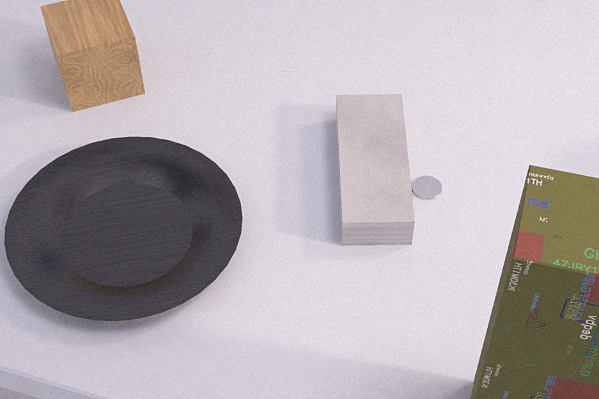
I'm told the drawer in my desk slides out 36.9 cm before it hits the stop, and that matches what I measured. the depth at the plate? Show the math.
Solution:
Physical size ≈ 16.5 cm
Endpoints: (5, 242), (241, 214)
Apparent size = √((241 - 5)² + (242 - 214)²) = 238 px
Focal length ≈ 1020 px
Depth = focal length × physical size / apparent size = 1020 × 16.5 / 238 = 70.7 cm
